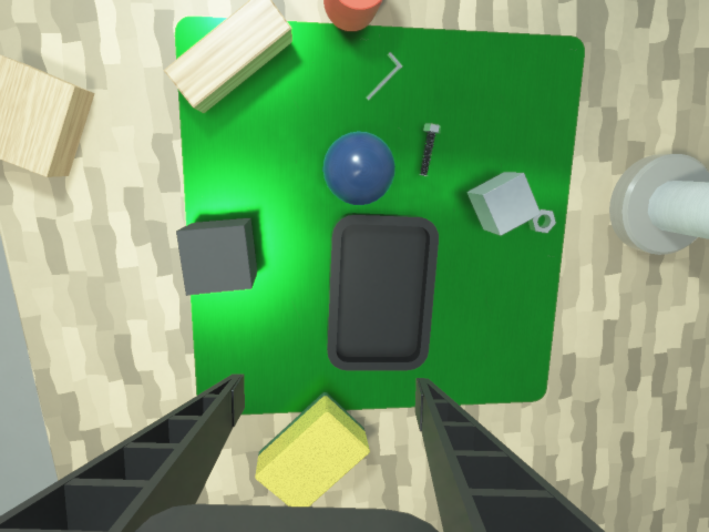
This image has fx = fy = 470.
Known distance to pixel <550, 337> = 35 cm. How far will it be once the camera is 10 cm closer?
25 cm.
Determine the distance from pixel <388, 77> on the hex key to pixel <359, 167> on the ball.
7.3 cm.
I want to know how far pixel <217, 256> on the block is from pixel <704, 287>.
35.8 cm.
